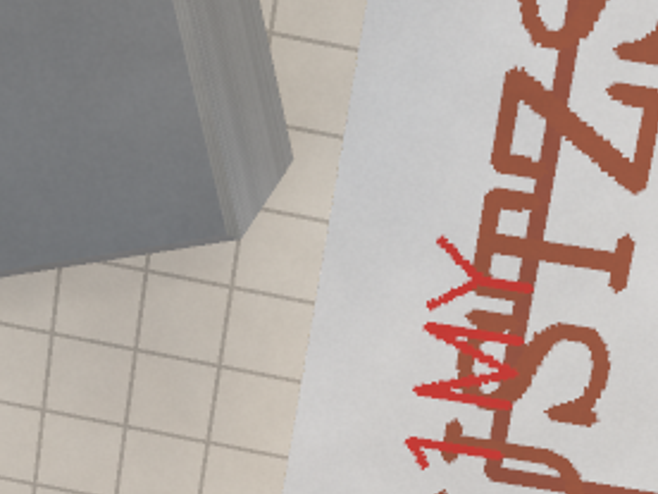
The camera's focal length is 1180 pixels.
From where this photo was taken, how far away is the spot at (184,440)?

Roughly 0.243 m from the viewpoint.

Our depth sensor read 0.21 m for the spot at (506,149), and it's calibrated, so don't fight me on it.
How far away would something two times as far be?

That would be 0.42 m.

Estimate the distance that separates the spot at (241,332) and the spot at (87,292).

Straight line: 0.03 m.

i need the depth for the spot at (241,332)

It's 0.228 m away.

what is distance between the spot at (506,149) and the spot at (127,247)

Straight line: 0.073 m.

